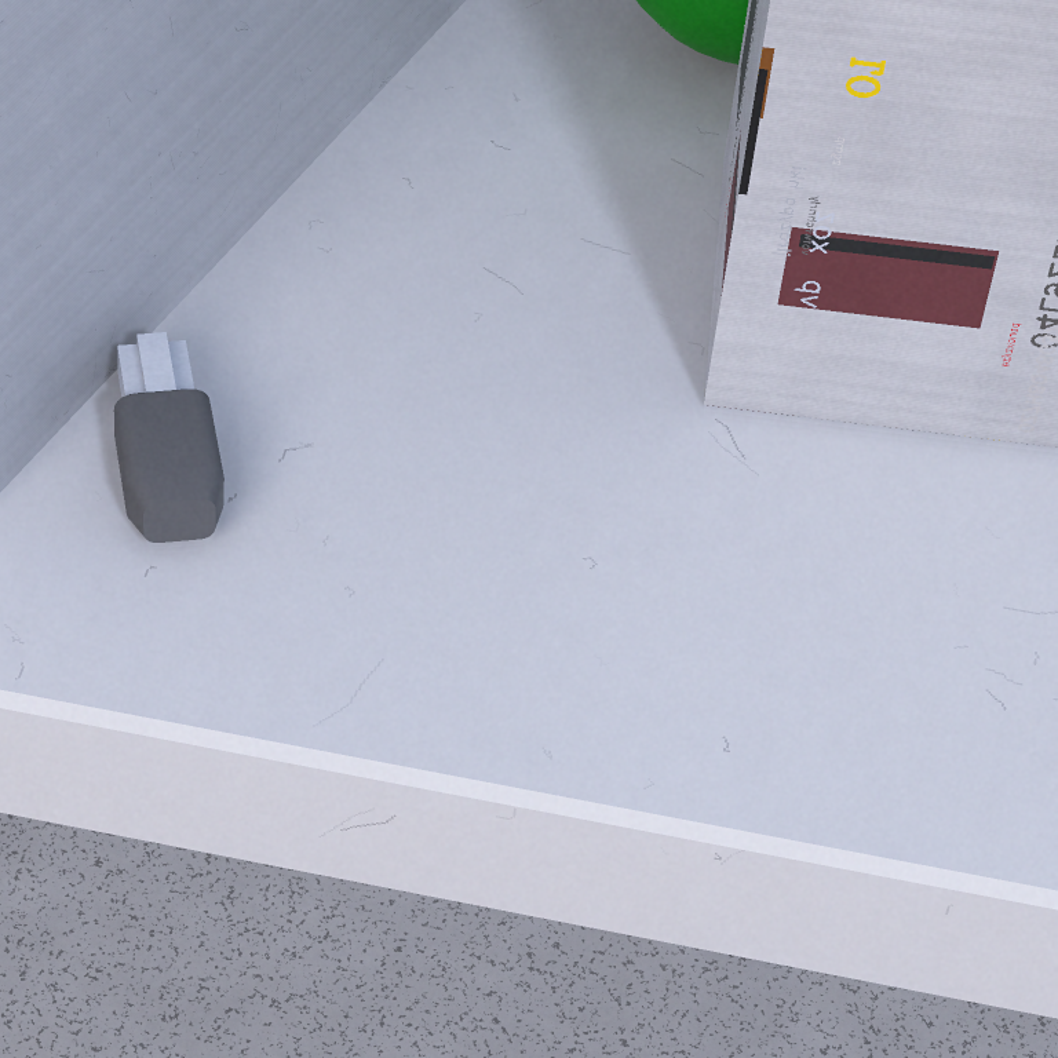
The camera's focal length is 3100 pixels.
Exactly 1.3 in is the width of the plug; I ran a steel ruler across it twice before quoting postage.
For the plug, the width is 1.3 in.
